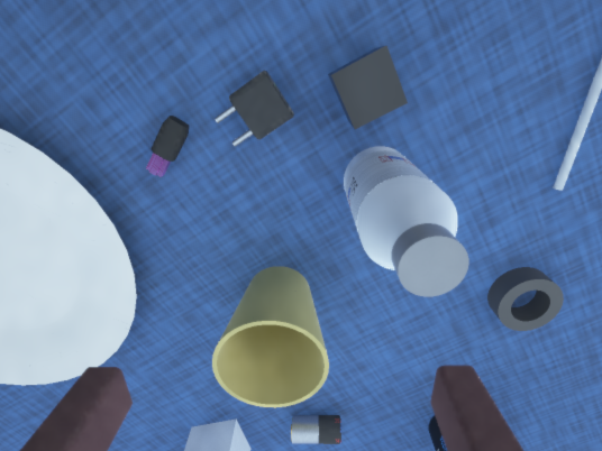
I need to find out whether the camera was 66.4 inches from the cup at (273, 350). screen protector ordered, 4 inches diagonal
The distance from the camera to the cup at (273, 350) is 11.1 inches.
